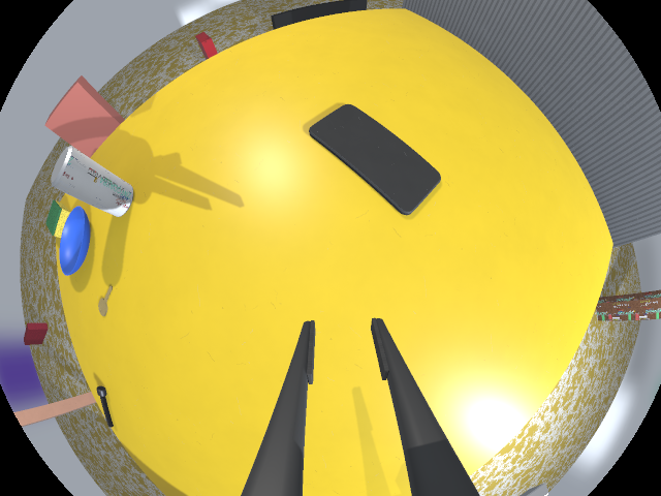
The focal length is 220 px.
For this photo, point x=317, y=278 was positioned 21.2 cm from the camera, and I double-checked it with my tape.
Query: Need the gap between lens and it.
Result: The depth is 21.2 cm.
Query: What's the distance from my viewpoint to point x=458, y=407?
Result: 18.2 cm.
